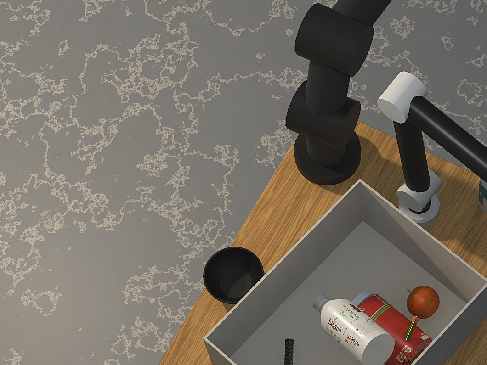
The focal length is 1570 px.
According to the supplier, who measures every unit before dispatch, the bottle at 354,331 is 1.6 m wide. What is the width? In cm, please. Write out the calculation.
1.6 m can't be right, so I'll go by the picture.
Distance from the camera ≈ 268.7 cm
Edge pixels: (339, 343), (364, 313)
Apparent span = sqrt((364 - 339)^2 + (343 - 313)^2) = 39 px
Actual span = distance from the camera * apparent span / focal length = 268.7 * 39 / 1570 = 6.7 cm
